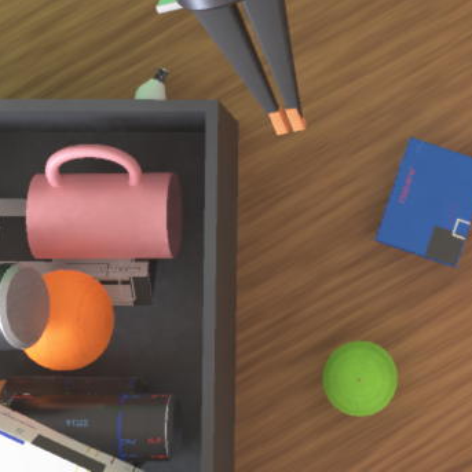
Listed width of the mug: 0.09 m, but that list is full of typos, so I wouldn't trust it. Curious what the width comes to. Around 0.12 m.
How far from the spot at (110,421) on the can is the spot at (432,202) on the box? Around 0.33 m.
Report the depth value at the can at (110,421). Around 1.4 m.
